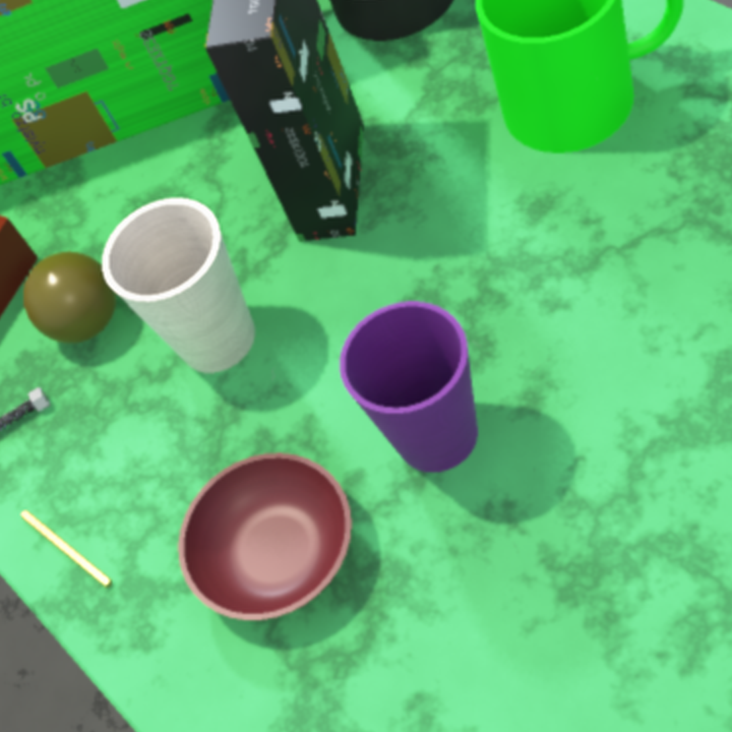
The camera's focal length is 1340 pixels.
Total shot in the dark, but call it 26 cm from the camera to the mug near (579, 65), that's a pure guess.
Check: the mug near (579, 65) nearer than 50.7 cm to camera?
no
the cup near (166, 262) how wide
approximately 6.1 cm
